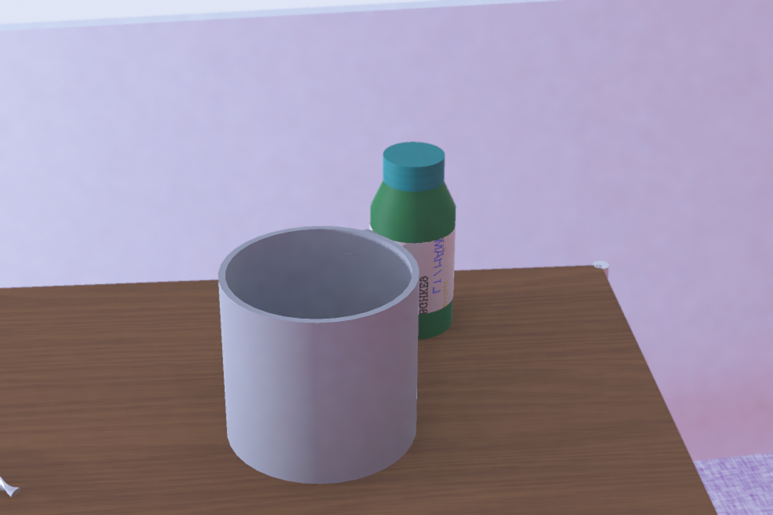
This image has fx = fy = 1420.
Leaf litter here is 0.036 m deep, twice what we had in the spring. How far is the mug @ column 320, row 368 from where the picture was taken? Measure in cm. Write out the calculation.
Physical span ≈ 8.3 cm
Endpoints: (223, 354), (417, 354)
Span in the image = 417 - 223 = 194 px
Distance from the camera = focal length * physical span / span in the image = 1420 * 8.3 / 194 = 60.8 cm
